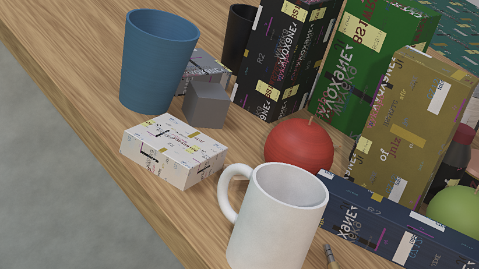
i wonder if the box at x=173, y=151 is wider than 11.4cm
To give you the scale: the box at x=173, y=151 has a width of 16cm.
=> Yes
